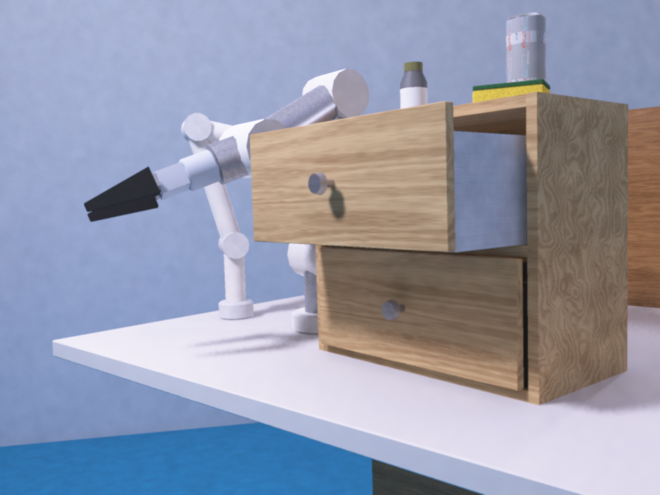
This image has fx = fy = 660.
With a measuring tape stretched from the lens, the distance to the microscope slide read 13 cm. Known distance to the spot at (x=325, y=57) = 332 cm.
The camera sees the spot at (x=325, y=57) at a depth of 332 cm.
